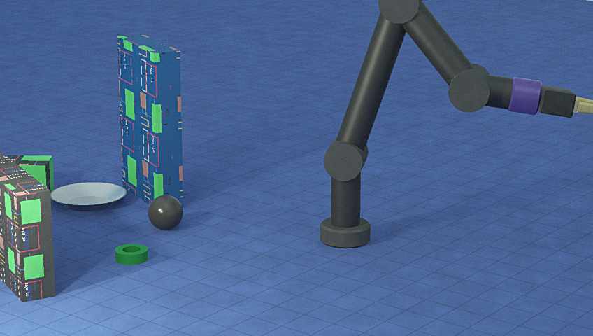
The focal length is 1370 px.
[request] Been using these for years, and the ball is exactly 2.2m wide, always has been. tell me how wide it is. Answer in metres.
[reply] Roughly 0.06m. The 2.2m figure must have the wrong number or unit.
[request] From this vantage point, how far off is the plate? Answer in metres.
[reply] 2.79m
